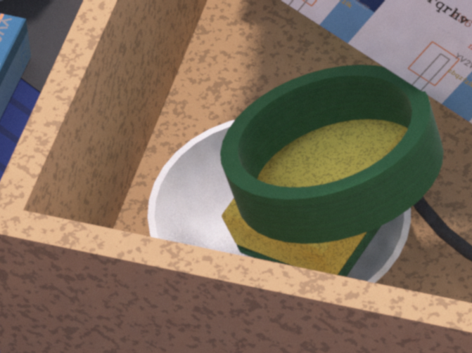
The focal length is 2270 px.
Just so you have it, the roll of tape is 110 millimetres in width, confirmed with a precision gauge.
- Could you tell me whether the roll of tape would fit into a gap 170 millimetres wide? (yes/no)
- Yes.
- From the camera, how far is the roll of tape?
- 1132 millimetres.
